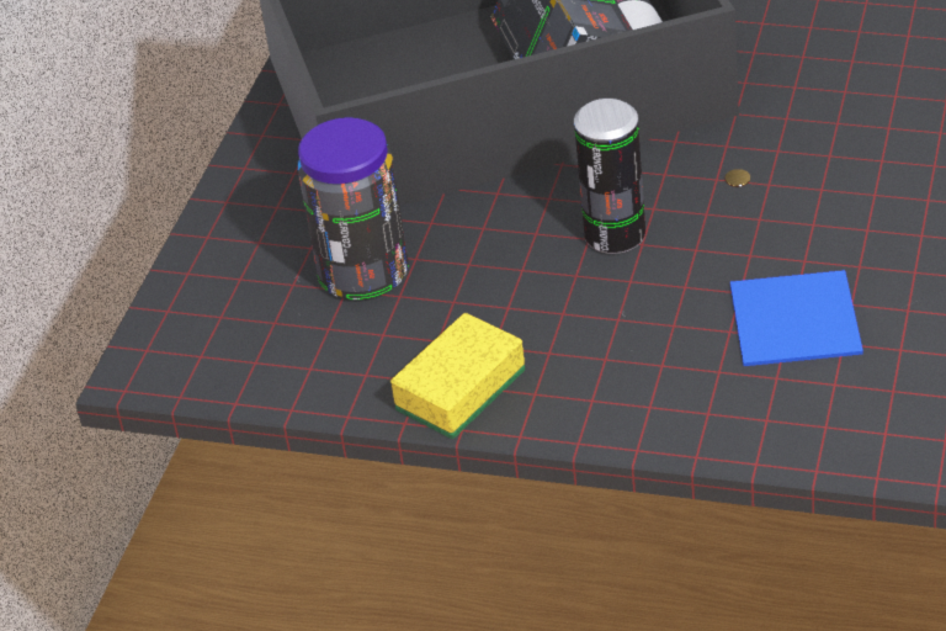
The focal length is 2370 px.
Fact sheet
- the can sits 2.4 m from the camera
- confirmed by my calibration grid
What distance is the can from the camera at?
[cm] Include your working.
Depth: about 240.0 cm (as stated)
So the depth is 240.0 cm.
